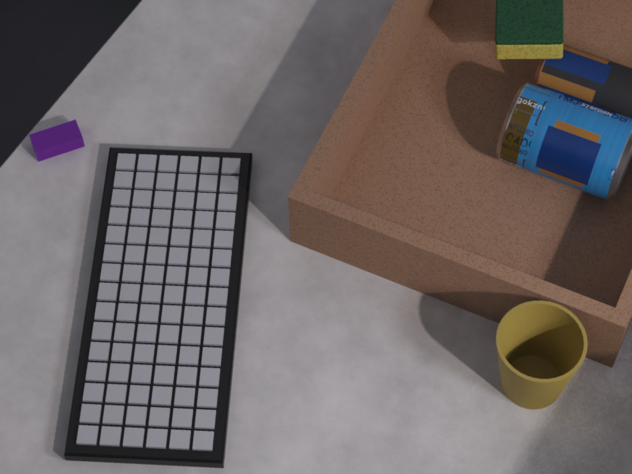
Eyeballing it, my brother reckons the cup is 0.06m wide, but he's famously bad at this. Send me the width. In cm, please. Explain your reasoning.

Depth ~ 125.8 cm
Endpoints: (498, 359), (586, 348)
Size in pixels = sqrt((586 - 498)**2 + (359 - 348)**2) = 89 px
Focal length ~ 1580 px
Actual size = depth * size in pixels / focal length = 125.8 * 89 / 1580 = 7.1 cm
